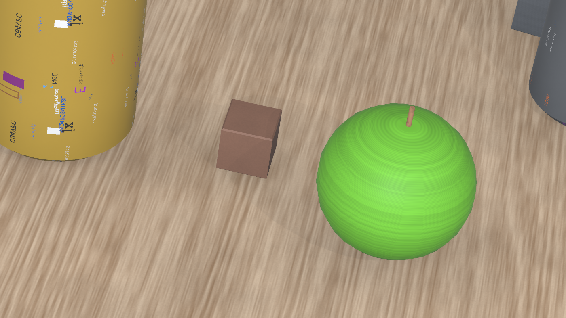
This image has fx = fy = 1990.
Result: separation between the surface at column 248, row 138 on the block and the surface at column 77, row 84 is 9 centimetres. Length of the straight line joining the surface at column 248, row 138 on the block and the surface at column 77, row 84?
9 centimetres
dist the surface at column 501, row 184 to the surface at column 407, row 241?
10.6 centimetres
